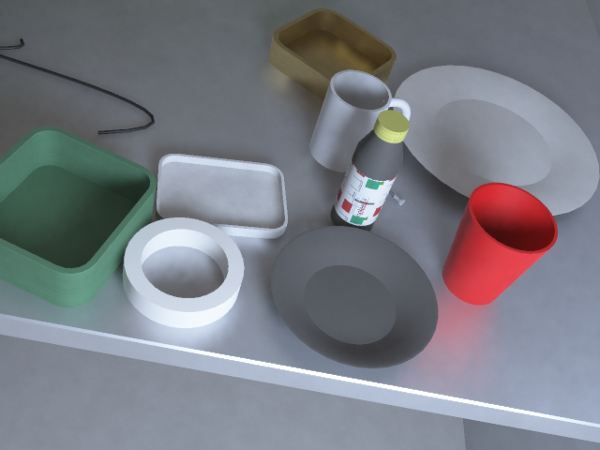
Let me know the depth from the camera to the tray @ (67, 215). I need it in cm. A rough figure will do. 68 cm
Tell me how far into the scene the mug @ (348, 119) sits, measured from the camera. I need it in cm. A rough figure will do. 75 cm
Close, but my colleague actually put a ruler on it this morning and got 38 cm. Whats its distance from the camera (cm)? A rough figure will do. 38 cm
